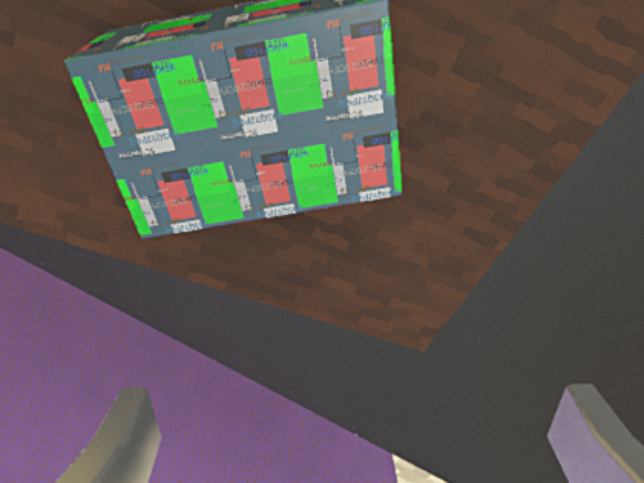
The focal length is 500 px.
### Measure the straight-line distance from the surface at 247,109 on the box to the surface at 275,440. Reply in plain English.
Roughly 28.8 inches.

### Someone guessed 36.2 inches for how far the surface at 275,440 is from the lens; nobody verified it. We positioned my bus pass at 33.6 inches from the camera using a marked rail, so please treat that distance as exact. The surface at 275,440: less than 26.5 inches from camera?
Nope.

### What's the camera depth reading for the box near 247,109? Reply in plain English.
9.3 inches, roughly.

